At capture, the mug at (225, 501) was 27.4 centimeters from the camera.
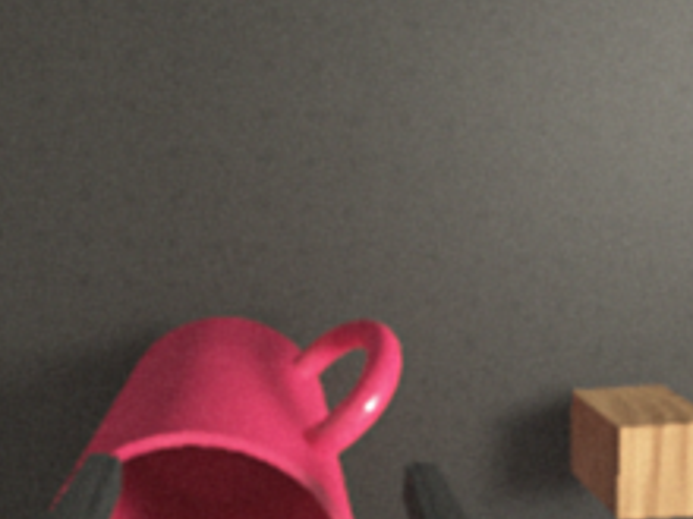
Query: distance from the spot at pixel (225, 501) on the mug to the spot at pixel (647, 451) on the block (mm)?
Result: 172
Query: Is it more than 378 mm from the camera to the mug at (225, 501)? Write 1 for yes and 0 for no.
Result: 0
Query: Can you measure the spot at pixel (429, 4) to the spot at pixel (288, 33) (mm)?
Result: 56
